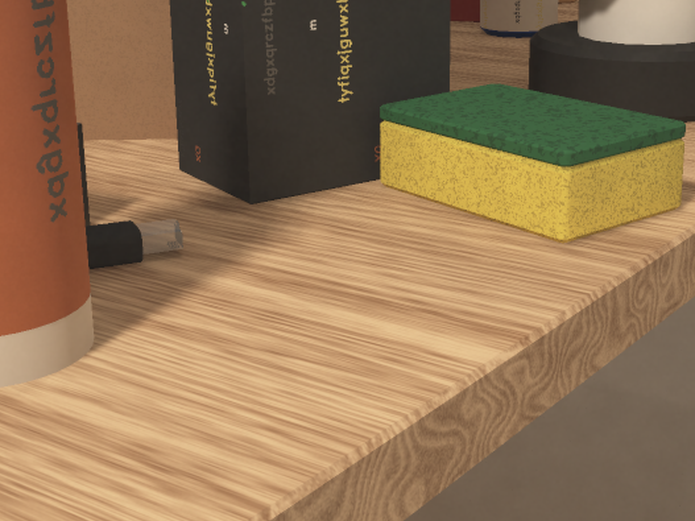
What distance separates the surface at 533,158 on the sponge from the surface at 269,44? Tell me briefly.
I get 114 mm.
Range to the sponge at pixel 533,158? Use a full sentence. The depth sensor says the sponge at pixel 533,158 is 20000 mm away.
About 467 mm, going by the photo. Is 20000 mm a typo?
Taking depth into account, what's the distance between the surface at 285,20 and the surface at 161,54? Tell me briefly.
Straight line: 126 mm.
